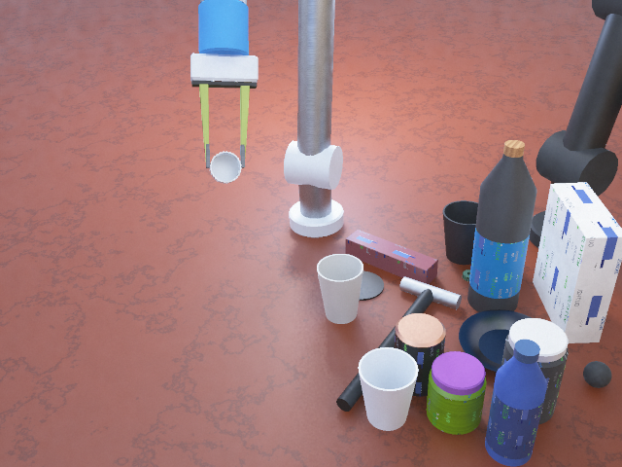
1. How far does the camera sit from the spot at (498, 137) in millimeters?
1704
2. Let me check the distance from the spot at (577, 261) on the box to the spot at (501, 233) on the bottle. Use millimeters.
120
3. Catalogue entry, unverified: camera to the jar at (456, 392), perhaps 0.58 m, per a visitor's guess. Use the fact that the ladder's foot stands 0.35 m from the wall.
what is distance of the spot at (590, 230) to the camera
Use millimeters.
940
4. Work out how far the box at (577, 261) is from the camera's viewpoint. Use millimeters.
959
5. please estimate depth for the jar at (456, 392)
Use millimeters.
849
